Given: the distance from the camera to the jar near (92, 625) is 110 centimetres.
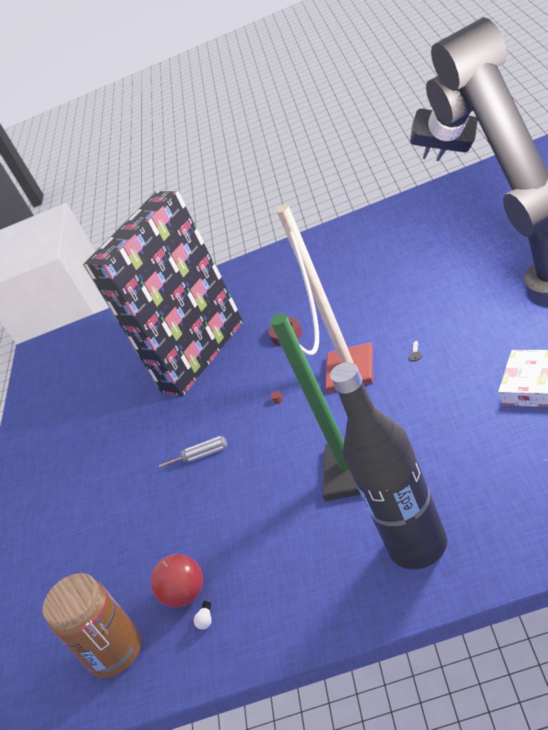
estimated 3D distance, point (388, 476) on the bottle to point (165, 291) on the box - 62.8 centimetres
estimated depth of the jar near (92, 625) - 110 centimetres
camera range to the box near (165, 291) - 149.6 centimetres
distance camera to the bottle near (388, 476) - 101 centimetres
